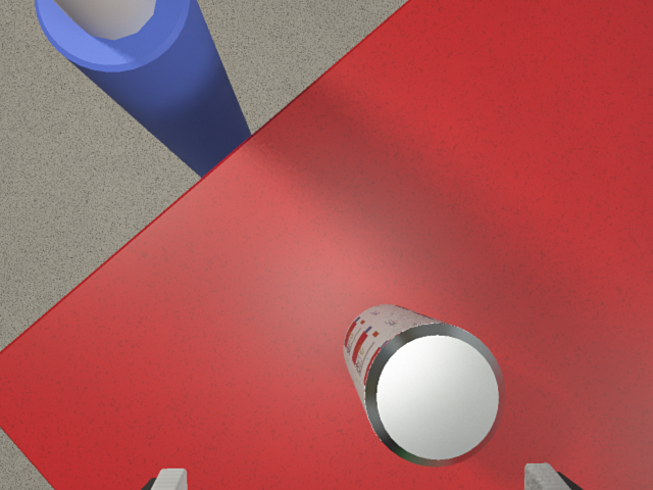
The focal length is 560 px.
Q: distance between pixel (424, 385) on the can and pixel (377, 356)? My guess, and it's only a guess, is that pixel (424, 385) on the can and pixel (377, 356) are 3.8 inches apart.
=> Approx. 0.8 inches.
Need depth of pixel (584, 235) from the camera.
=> Approx. 13.6 inches.
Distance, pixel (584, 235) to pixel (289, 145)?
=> Approx. 7.5 inches.
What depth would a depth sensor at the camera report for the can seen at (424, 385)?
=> Approx. 8 inches.
